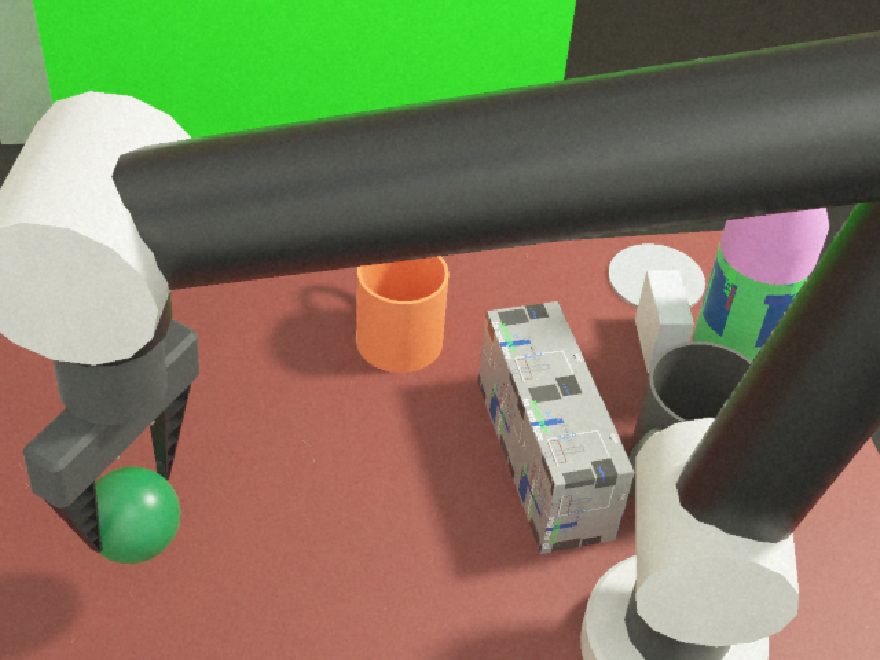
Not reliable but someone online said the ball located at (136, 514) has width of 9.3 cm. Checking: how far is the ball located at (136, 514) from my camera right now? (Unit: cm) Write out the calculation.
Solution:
Physical size ≈ 5.3 cm
Edges: (99, 516), (179, 513)
Size in the image = √((179 - 99)² + (516 - 513)²) = 80 px
Focal length ≈ 1270 px
Depth = focal length · physical size / size in the image = 1270 · 5.3 / 80 = 84.1 cm
